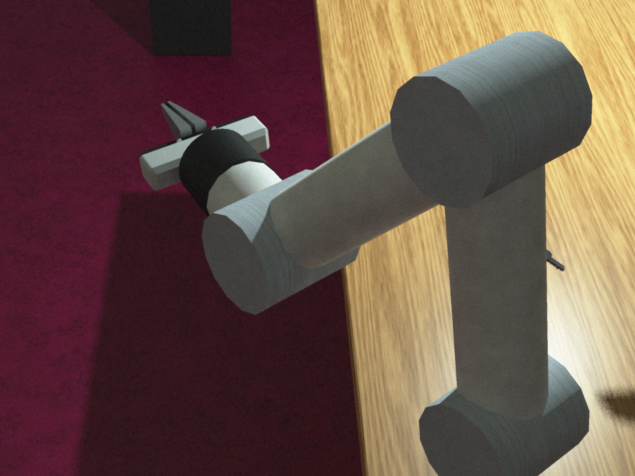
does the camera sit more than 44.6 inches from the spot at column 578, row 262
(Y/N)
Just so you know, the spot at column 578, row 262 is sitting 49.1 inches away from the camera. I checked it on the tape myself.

Y.

